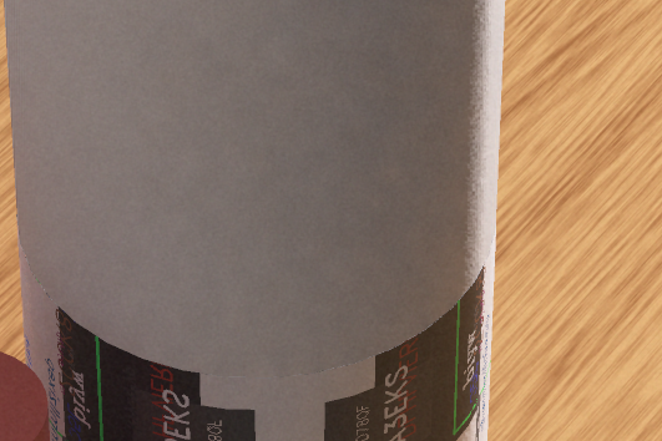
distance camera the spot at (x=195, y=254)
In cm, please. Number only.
74.4
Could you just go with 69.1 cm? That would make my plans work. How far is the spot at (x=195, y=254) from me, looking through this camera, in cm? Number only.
74.4
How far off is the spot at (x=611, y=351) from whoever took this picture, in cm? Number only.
98.6
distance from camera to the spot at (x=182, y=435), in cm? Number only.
77.5
